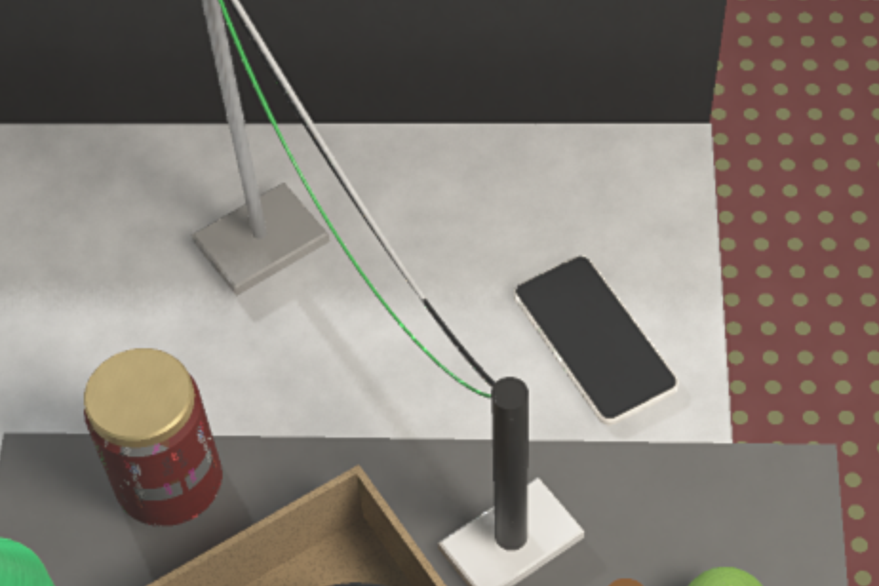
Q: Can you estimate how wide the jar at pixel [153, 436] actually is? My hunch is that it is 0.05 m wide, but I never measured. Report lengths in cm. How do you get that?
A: Distance from the camera ≈ 134.5 cm
Edge pixels: (100, 454), (206, 419)
Apparent span = √((206 - 100)² + (454 - 419)²) = 112 px
Focal length ≈ 1800 px
Real span = distance from the camera × apparent span / focal length = 134.5 × 112 / 1800 = 8.4 cm
